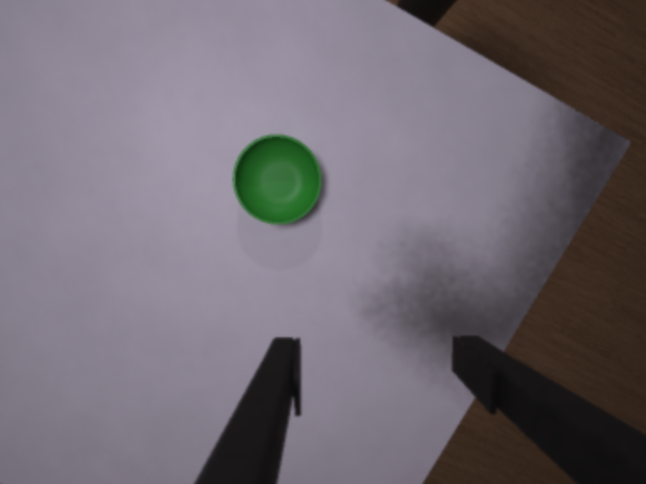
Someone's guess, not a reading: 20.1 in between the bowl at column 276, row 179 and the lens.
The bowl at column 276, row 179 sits 15.7 in from the camera.
